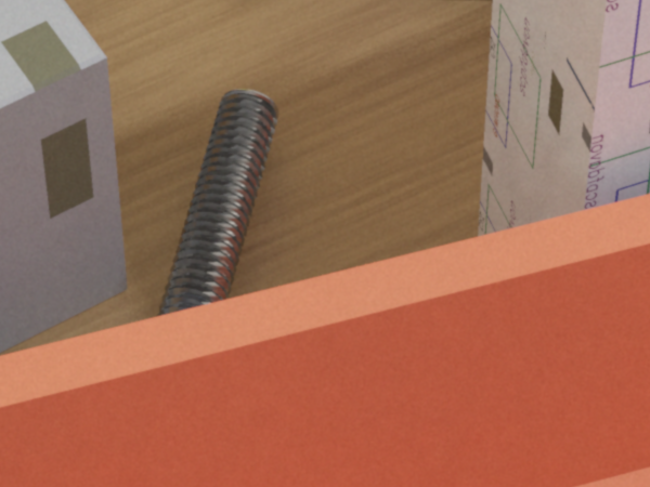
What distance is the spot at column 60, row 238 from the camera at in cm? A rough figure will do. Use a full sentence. The depth of the spot at column 60, row 238 is 60 centimetres.
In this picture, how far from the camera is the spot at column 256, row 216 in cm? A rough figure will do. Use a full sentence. The z-distance from the camera to the spot at column 256, row 216 is 64 centimetres.
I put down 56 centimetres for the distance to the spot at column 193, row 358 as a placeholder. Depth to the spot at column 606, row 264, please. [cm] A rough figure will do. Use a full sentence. Measured from the camera, the spot at column 606, row 264 is 54 centimetres away.
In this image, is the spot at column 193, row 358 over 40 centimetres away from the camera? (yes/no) yes
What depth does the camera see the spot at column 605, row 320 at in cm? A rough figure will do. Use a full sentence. The distance from the camera to the spot at column 605, row 320 is 55 centimetres.
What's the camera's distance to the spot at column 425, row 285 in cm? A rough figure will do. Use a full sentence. The camera is separated from the spot at column 425, row 285 by 53 centimetres.
